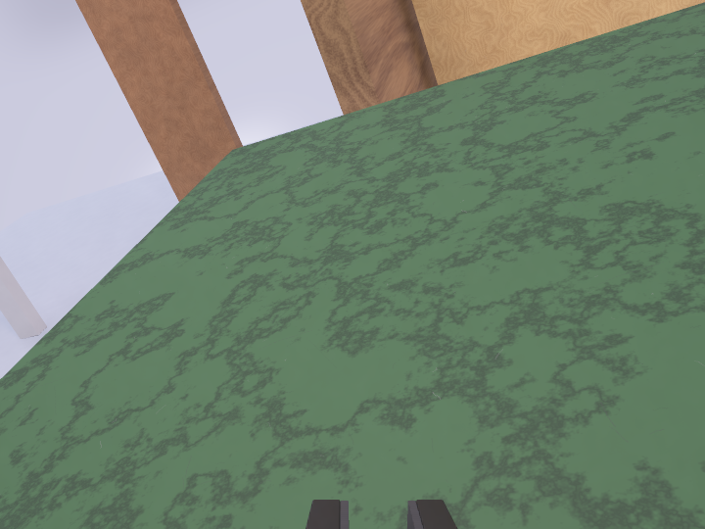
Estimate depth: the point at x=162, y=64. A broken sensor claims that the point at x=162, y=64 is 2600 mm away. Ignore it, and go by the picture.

Depth: 2039 mm.

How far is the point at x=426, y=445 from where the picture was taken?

Approximately 346 mm.

